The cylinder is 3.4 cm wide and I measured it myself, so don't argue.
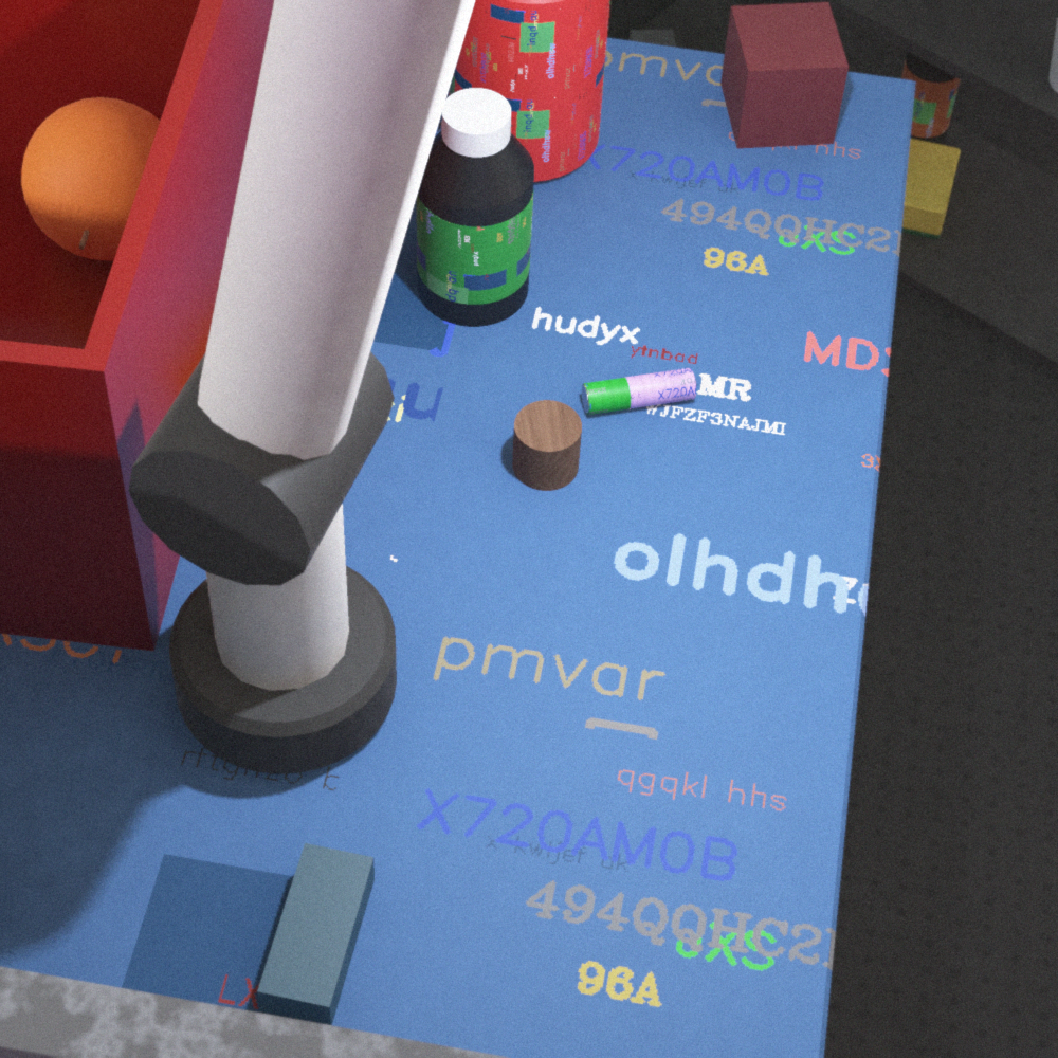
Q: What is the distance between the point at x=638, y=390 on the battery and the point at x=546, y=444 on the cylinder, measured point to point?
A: 7.3 cm
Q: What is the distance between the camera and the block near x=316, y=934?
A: 91.1 cm
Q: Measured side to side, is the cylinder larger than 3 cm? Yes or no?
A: yes
